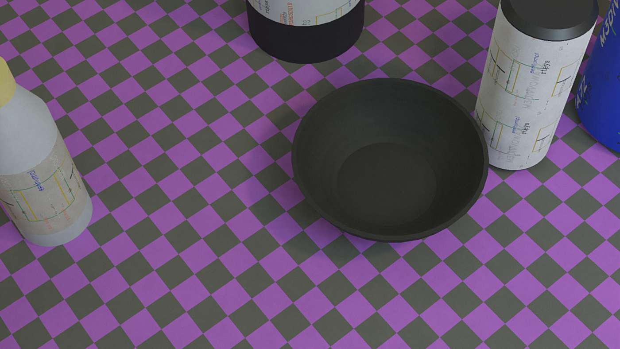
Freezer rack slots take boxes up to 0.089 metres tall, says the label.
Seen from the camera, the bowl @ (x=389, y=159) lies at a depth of 0.56 metres.
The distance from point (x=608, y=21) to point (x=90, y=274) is 0.35 metres.
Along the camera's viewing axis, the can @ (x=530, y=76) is 0.47 metres out.
